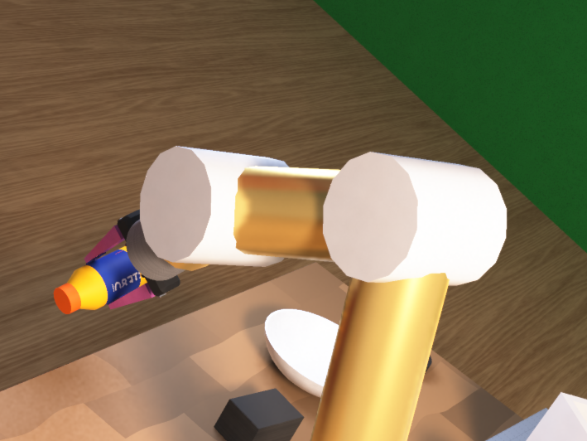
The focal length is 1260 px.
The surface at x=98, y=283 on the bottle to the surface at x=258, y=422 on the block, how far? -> About 8.8 inches
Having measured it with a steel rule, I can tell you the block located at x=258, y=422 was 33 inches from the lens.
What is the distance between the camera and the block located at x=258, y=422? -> 33 inches
